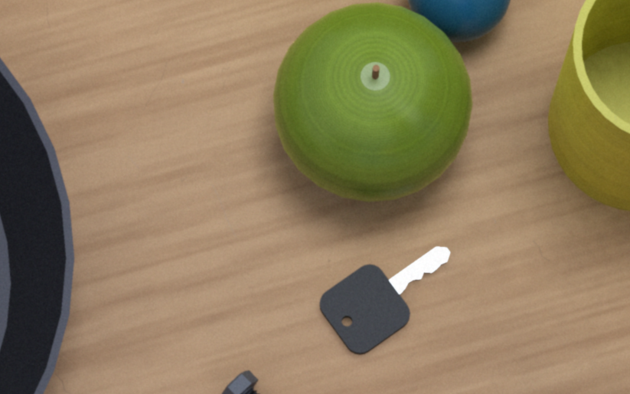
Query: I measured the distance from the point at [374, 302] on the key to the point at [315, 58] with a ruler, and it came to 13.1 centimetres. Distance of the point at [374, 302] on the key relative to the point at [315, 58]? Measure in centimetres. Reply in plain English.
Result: Measured point to point, the point at [374, 302] on the key and the point at [315, 58] are 13.1 centimetres apart.
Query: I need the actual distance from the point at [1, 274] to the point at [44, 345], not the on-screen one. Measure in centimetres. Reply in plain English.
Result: From the point at [1, 274] to the point at [44, 345] it is 6.9 centimetres.
